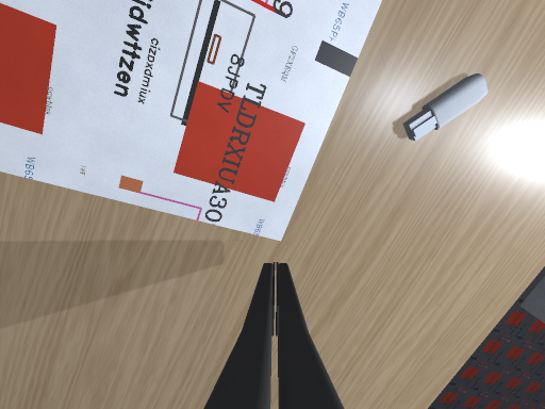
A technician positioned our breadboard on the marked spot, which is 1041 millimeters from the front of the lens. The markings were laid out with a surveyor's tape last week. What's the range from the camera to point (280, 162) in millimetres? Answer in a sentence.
I'd estimate 176 millimeters.

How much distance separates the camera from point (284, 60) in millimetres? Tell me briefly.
156 millimeters or so.

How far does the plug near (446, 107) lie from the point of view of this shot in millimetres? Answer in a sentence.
That's 172 millimeters.

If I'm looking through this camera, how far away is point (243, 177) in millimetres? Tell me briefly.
Estimated at 175 millimeters.

